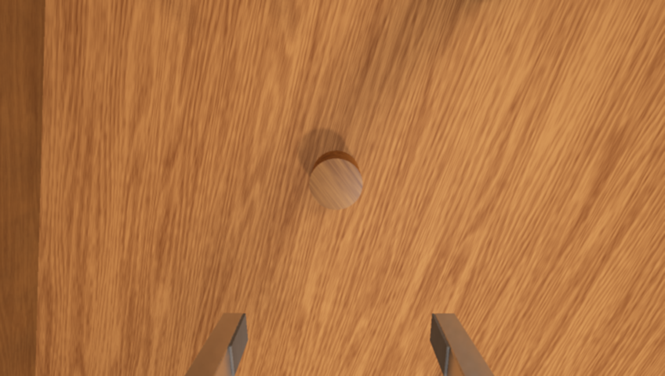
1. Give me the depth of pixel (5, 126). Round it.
0.3 m
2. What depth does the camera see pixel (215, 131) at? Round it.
0.34 m
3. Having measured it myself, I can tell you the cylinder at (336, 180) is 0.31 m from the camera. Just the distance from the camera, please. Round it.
0.31 m
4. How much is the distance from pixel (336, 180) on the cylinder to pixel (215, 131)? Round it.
0.14 m
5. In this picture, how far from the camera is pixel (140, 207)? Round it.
0.37 m
